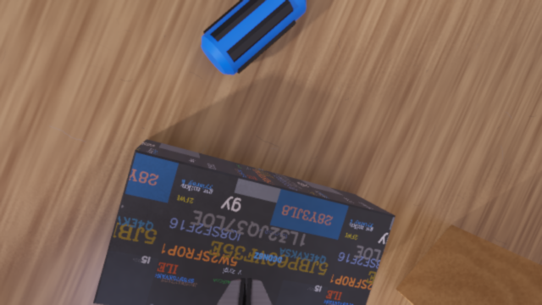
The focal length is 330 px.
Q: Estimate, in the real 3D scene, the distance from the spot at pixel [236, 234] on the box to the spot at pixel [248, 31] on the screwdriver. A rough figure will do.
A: 8 cm
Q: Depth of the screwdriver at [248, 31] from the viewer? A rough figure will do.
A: 14 cm
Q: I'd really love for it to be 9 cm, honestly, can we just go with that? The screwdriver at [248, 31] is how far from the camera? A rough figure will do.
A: 14 cm
